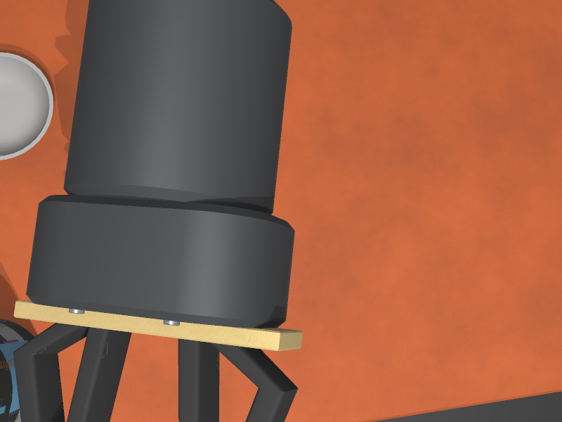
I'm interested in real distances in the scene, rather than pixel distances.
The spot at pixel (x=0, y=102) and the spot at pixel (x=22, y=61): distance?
3.7 centimetres
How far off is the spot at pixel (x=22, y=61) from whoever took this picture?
55.9 centimetres
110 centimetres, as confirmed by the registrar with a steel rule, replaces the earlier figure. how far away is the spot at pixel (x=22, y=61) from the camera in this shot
110 centimetres
